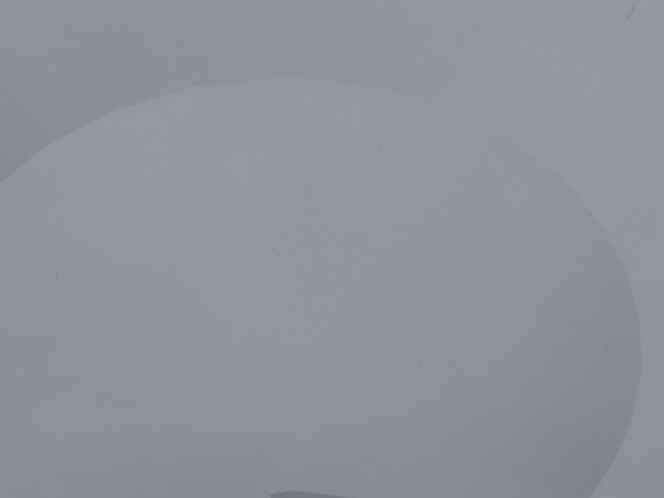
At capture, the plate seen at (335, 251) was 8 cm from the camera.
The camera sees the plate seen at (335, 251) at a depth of 8 cm.
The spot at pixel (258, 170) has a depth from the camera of 7 cm.
